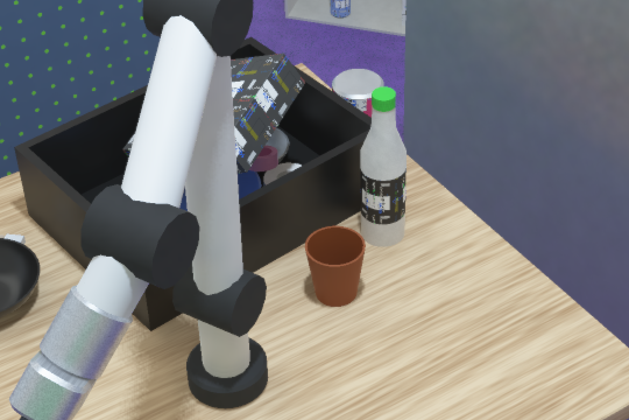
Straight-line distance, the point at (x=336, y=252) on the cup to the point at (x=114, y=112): 38 cm.
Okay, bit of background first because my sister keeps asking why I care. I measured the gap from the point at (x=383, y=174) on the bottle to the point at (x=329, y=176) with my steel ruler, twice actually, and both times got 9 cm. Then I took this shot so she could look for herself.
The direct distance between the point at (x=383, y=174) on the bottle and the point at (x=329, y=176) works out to 9 cm.
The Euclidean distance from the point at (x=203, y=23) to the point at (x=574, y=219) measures 96 cm.
